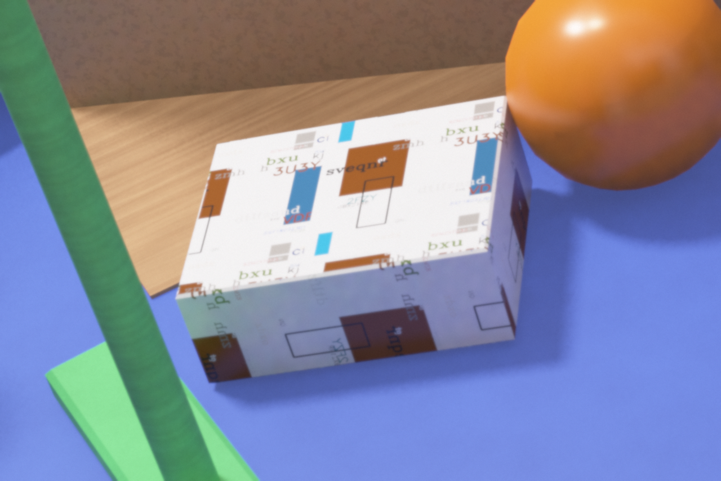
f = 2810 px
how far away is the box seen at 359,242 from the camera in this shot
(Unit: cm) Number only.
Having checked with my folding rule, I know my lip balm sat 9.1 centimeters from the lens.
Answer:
75.3
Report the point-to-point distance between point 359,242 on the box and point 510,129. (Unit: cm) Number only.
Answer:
6.4
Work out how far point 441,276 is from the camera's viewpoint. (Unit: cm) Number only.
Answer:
74.1
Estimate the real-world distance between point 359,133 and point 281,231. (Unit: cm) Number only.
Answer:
4.6
